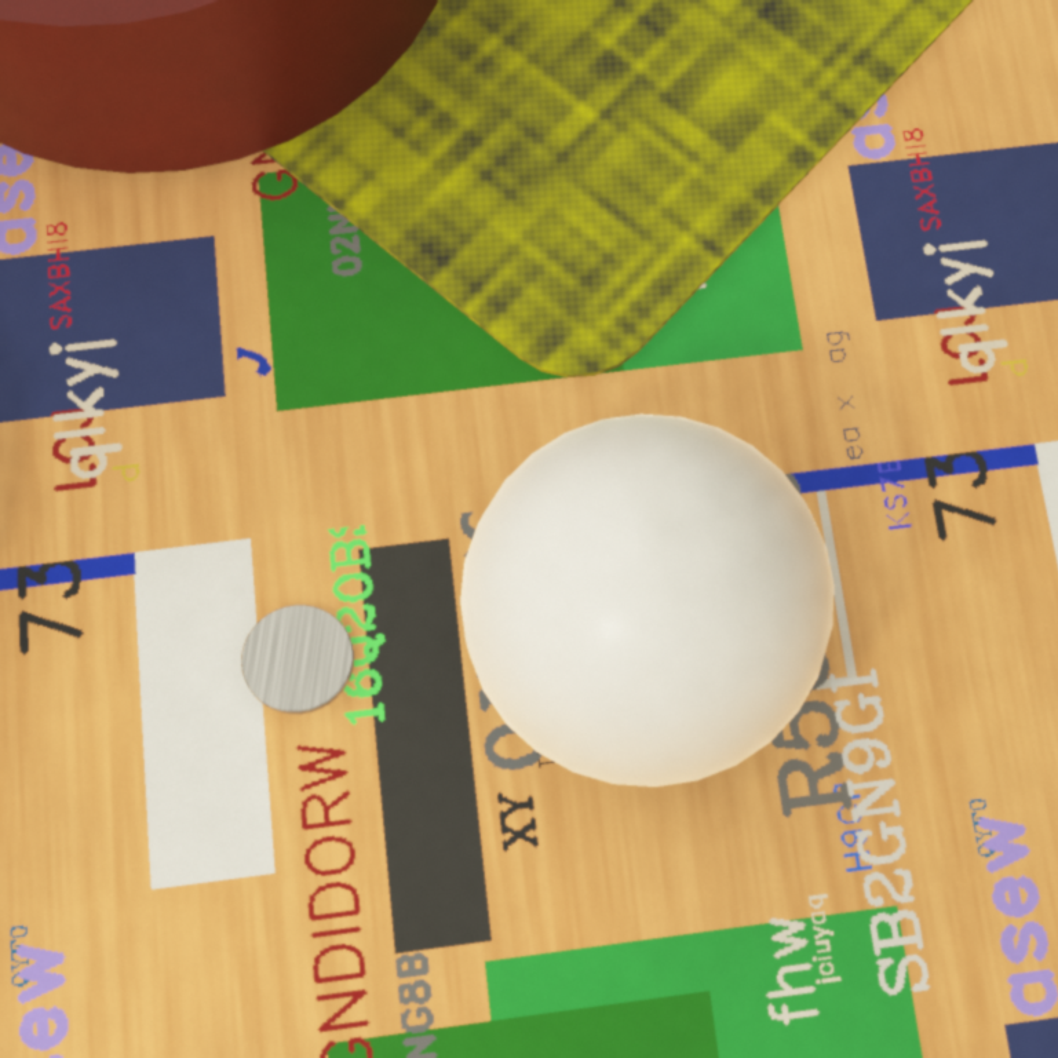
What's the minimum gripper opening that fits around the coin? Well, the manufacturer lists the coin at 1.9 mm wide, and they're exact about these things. Roughly 1.9 centimetres. The 1.9 mm figure must have the wrong number or unit.
